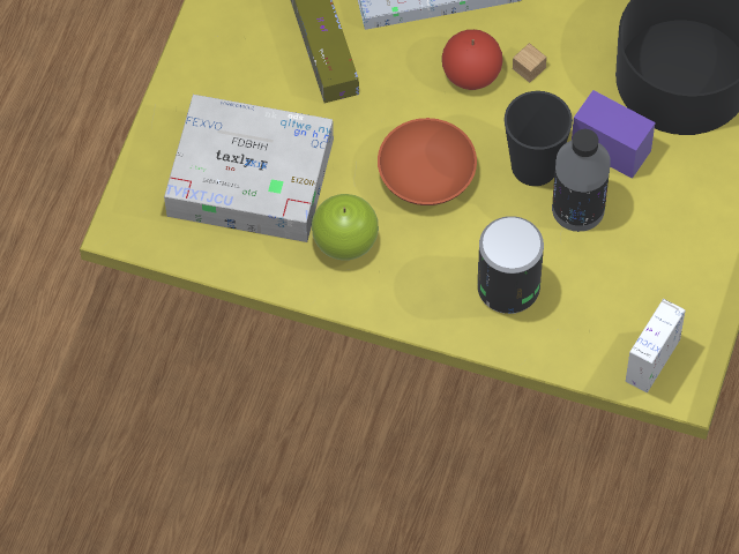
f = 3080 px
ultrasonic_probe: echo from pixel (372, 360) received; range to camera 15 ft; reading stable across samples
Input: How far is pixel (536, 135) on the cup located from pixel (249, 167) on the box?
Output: 1.1 ft.
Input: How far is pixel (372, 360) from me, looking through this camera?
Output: 15 ft.
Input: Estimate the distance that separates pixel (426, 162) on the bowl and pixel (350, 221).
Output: 0.5 ft.
